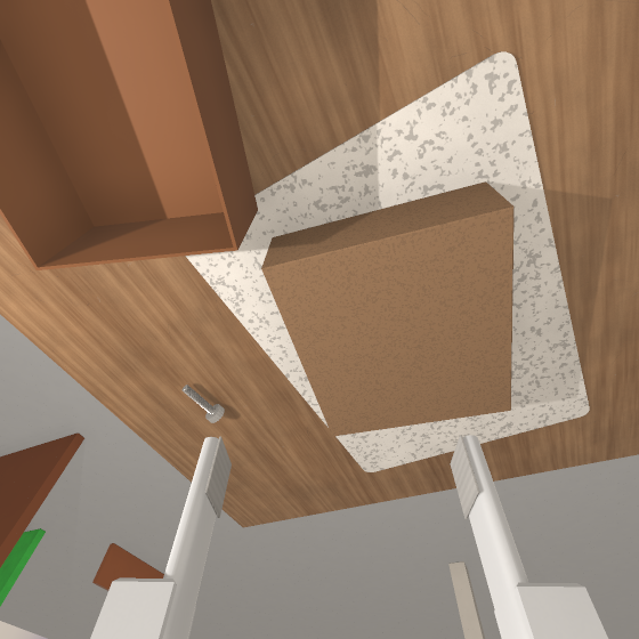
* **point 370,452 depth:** 43.5 cm
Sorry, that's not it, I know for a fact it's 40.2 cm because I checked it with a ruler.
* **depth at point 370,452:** 40.2 cm
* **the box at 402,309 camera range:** 23.5 cm
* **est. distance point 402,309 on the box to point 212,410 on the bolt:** 22 cm
